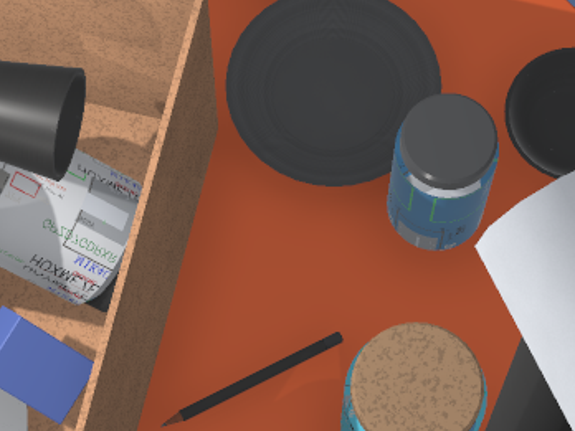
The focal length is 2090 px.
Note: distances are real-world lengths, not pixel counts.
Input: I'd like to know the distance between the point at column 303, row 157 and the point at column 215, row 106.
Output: I'd say 6.9cm.
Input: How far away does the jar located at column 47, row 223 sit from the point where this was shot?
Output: That's 125.1cm.
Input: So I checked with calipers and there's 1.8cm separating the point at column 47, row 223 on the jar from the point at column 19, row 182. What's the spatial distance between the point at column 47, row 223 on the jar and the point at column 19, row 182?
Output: I get 1.8cm.
